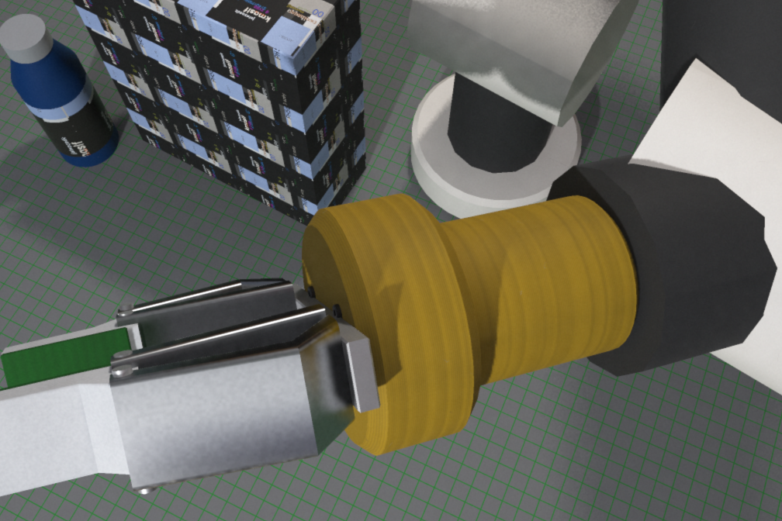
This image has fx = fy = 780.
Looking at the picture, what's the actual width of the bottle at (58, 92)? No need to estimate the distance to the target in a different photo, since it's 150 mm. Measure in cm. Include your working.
Distance ≈ 53.3 cm
Edges: (28, 109), (84, 71)
Size in pixels = sqrt((84 - 28)^2 + (109 - 71)^2) = 68 px
Actual size = distance * size in pixels / focal length = 53.3 * 68 / 780 = 4.6 cm
